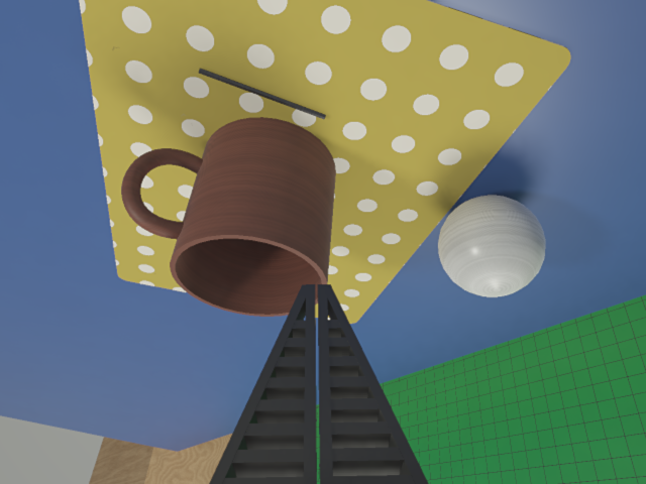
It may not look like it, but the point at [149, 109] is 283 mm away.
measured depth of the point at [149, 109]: 283 mm
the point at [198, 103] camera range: 277 mm
